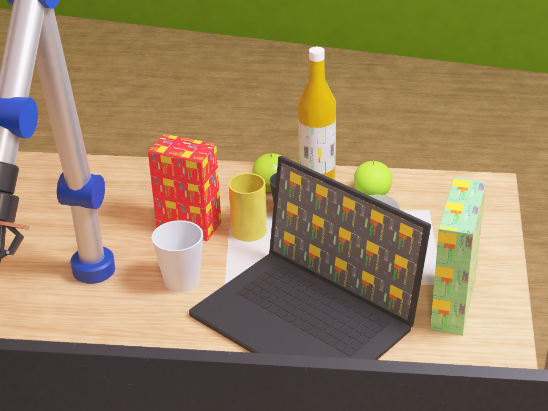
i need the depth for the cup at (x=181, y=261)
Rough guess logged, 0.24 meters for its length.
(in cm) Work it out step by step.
Actual span: about 12.9 cm
Endpoints: (173, 221), (192, 289)
Span in pixels = sqrt((192 - 173)^2 + (289 - 221)^2) = 71 px
Focal length: about 1080 px
Depth = focal length * actual span / span in pixels = 1080 * 12.9 / 71 = 196.2 cm
